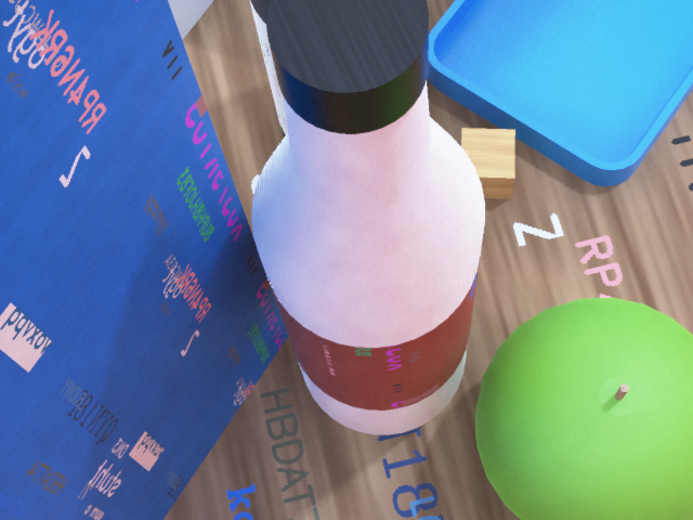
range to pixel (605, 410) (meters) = 0.352
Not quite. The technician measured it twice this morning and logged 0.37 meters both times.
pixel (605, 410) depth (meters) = 0.37
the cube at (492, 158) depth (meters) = 0.463
